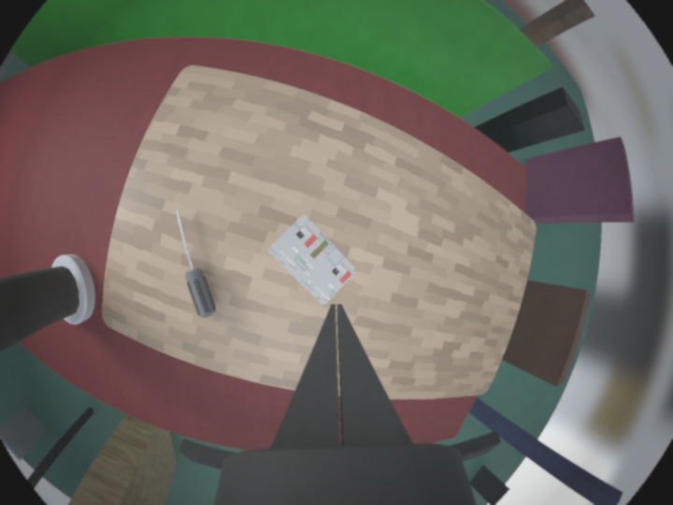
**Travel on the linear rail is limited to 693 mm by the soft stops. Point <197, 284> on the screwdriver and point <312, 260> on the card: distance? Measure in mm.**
123 mm

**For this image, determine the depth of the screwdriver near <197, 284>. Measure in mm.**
205 mm

